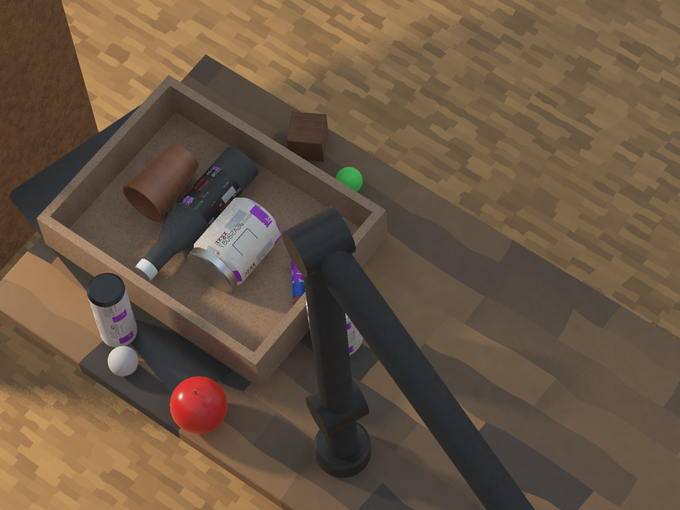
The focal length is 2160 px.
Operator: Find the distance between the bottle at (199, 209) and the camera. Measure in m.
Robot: Measured from the camera, the bottle at (199, 209) is 3.1 m away.
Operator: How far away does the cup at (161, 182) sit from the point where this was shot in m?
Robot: Measured from the camera, the cup at (161, 182) is 3.12 m away.
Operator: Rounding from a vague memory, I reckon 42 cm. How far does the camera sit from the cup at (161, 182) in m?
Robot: The distance between the lens and the cup at (161, 182) is 3.12 m.
